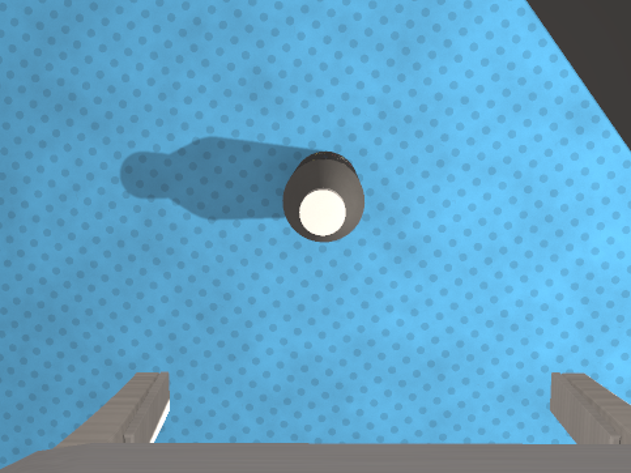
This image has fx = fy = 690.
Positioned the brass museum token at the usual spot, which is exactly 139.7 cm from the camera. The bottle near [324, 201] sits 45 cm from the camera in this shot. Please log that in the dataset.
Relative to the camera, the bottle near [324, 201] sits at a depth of 45 cm.
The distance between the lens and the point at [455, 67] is 61.6 cm.
